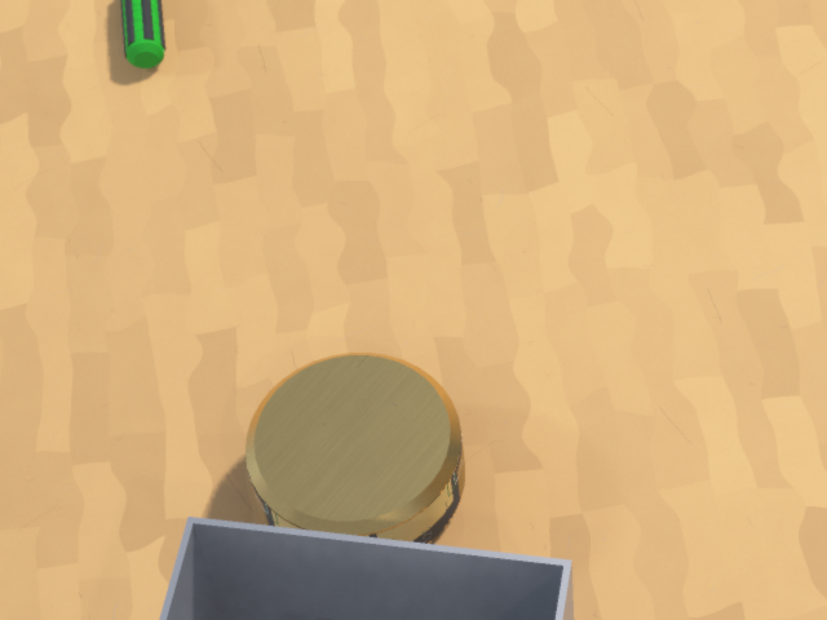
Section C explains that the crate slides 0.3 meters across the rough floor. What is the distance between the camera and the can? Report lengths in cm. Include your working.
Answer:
Actual span ~ 8.5 cm
Endpoints: (248, 431), (462, 455)
Span in the image = sqrt((462 - 248)**2 + (455 - 431)**2) = 215 px
Focal length ~ 2090 px
Depth = focal length * actual span / span in the image = 2090 * 8.5 / 215 = 82.6 cm
